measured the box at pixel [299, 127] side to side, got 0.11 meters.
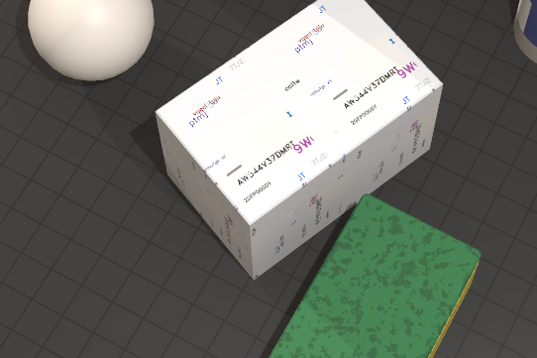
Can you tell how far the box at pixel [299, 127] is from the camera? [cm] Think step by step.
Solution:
Real size = 11.0 cm, as given
Endpoints: (192, 204), (407, 44)
Apparent size = √((407 − 192)² + (204 − 44)²) = 268 px
Focal length ≈ 1420 px
Depth = focal length × real size ÷ apparent size = 1420 × 11.0 ÷ 268 = 58.3 cm
